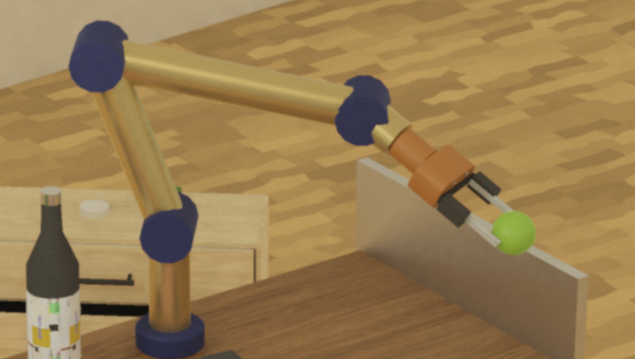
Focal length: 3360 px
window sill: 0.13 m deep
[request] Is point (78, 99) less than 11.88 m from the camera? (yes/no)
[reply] Yes.
